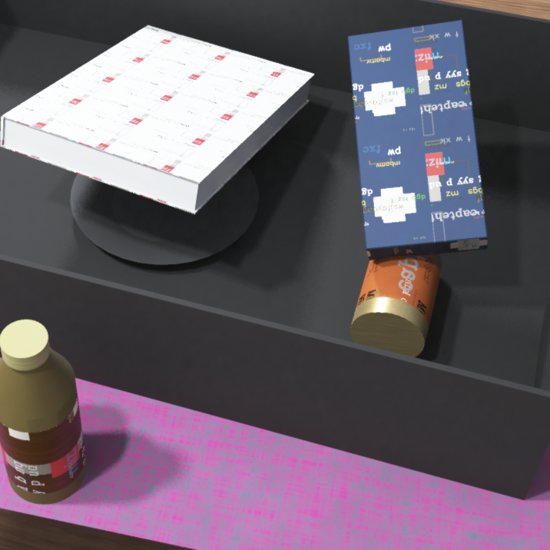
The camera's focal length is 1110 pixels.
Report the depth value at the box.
84.1 cm

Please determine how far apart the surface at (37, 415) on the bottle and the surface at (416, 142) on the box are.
35.8 cm

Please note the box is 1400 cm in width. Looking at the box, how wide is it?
It looks closer to 8.8 cm, so I'd double-check that 1400 cm.

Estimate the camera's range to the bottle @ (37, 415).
69.8 cm

